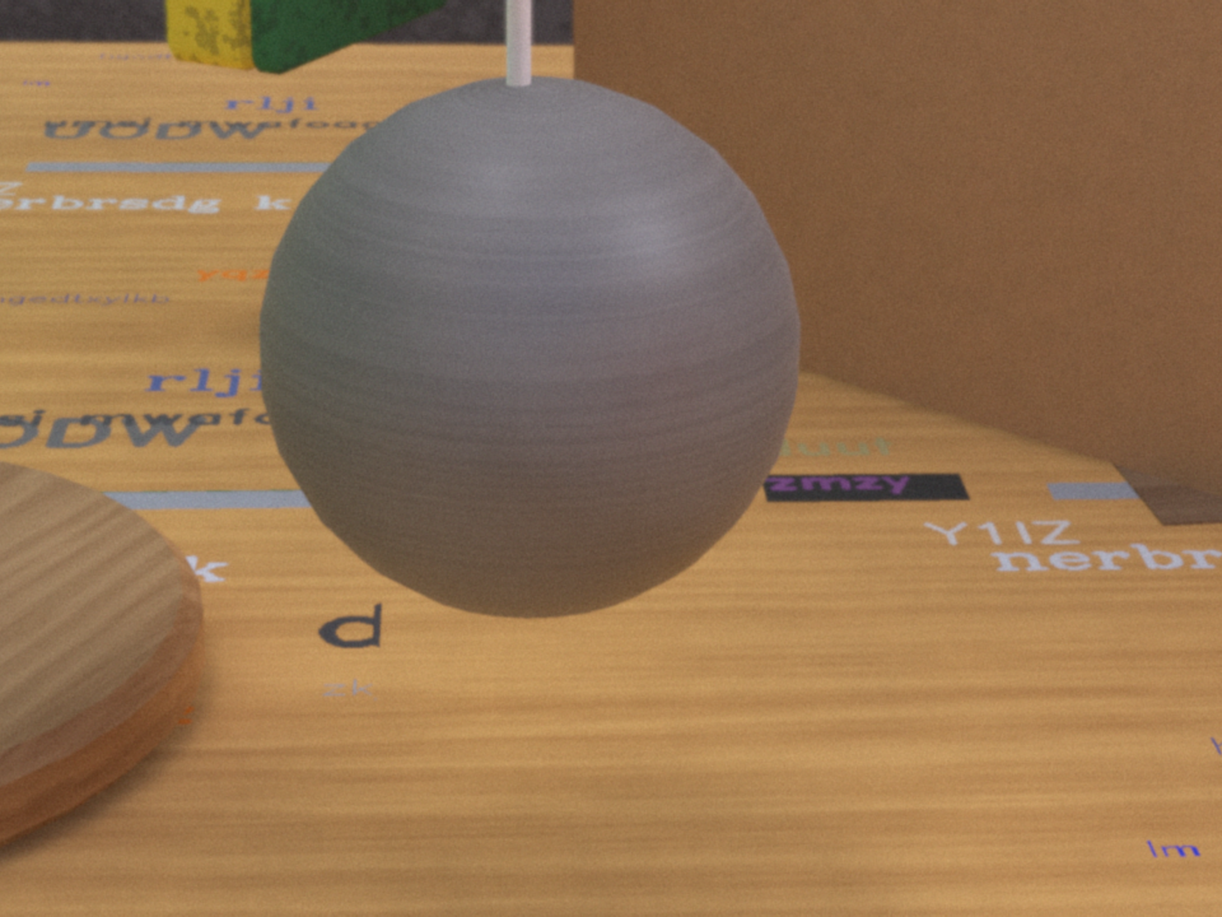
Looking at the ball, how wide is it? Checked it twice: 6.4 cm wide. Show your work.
Real size = 6.4 cm (given)
Answer: 6.4 cm
